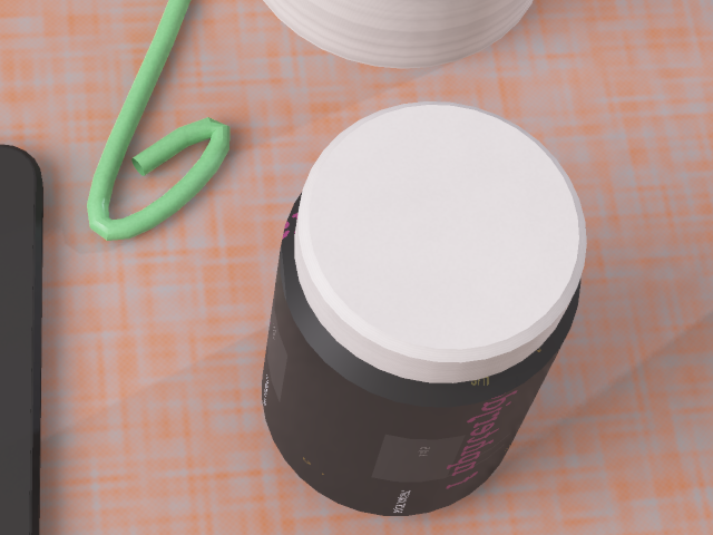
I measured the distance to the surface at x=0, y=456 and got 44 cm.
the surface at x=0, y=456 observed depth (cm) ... 44
